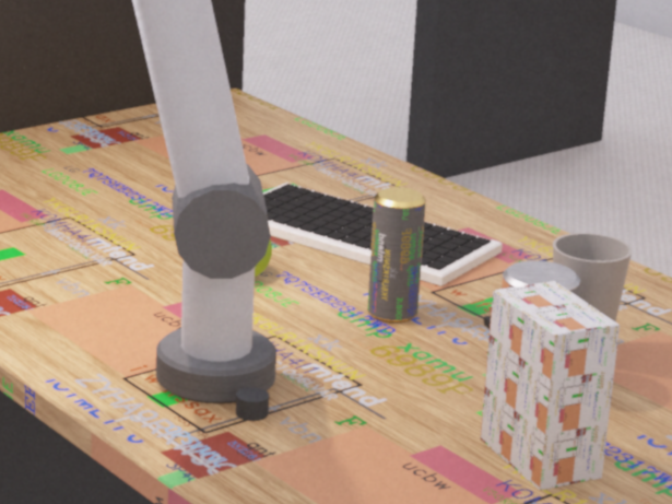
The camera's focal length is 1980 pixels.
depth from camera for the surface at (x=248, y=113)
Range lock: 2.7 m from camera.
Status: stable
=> 2.7 m
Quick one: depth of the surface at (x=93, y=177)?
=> 2.4 m
